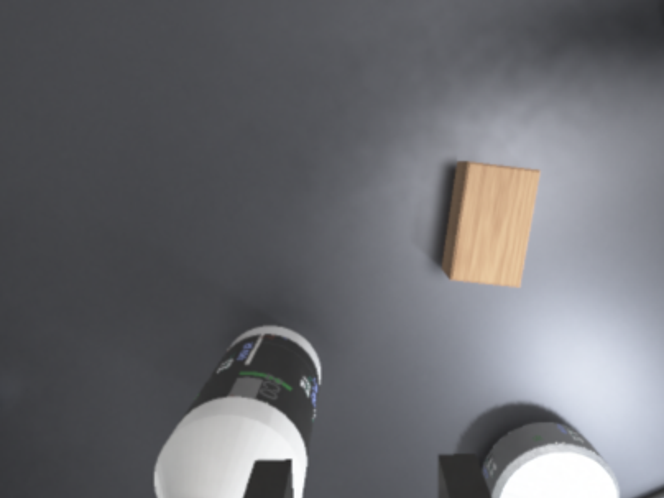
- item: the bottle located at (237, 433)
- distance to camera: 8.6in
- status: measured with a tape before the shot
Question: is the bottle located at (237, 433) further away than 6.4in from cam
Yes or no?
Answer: Yes

